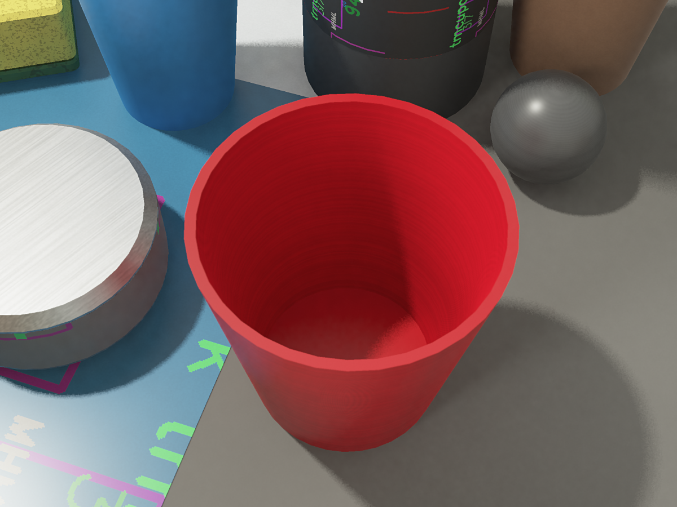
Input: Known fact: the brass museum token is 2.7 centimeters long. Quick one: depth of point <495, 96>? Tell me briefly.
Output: Depth: 40.6 centimeters.
